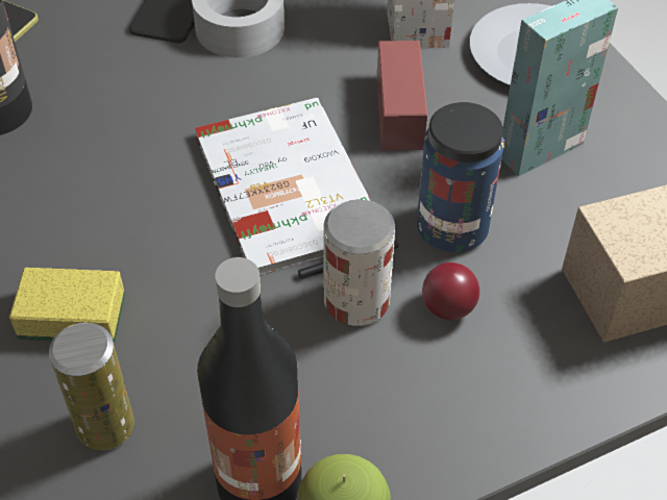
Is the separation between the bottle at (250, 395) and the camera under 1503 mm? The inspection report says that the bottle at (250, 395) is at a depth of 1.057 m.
yes
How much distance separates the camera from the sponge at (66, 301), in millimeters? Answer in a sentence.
The depth is 1391 mm.
